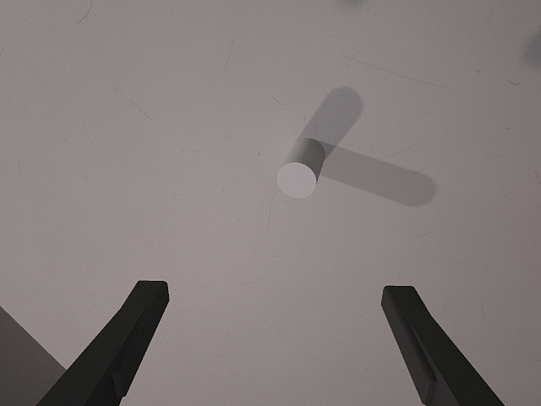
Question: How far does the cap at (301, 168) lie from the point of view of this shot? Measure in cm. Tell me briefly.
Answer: Relative to the camera, the cap at (301, 168) sits at a depth of 14.3 centimeters.

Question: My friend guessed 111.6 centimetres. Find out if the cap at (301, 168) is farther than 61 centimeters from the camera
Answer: no

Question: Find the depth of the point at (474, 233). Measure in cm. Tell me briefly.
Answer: Along the camera's viewing axis, the point at (474, 233) is 16.9 centimeters out.

